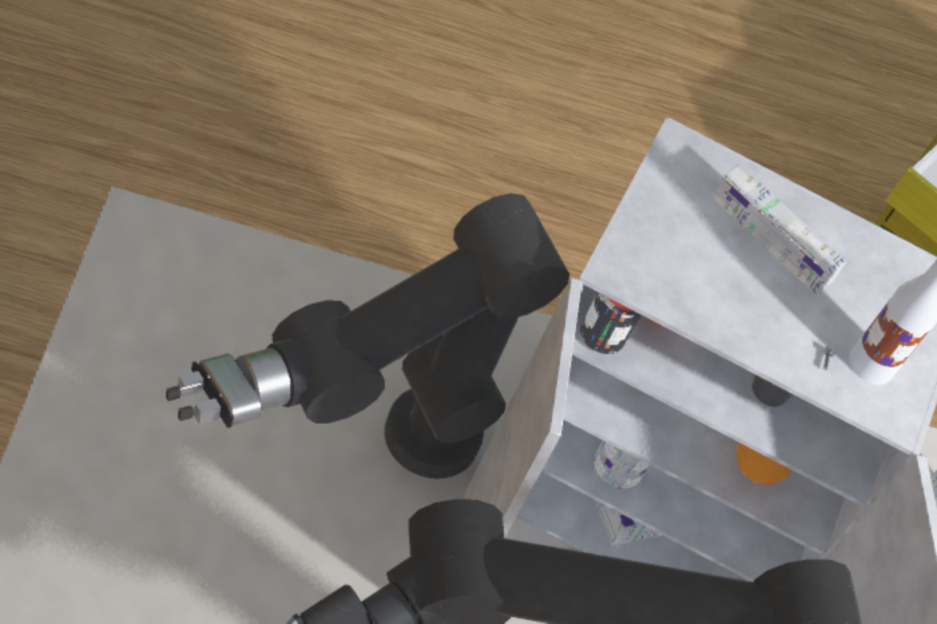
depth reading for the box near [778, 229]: 2.2 m
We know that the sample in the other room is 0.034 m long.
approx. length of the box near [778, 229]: 0.2 m
